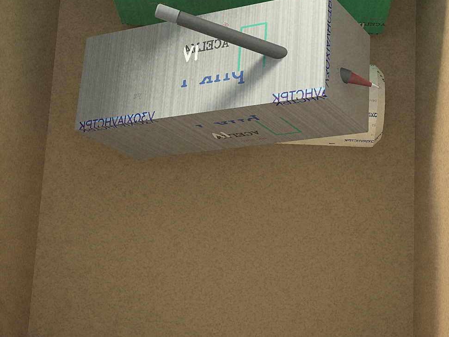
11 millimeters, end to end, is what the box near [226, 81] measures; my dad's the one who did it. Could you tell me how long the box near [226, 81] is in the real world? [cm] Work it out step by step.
11 millimeters can't be right, so I'll go by the picture.
Distance from the camera: about 59.8 cm
Edges: (79, 92), (369, 58)
Span in the image = sqrt((369 - 79)^2 + (92 - 58)^2) = 292 px
Focal length: about 880 px
Real span = distance from the camera * span in the image / focal length = 59.8 * 292 / 880 = 19.8 cm
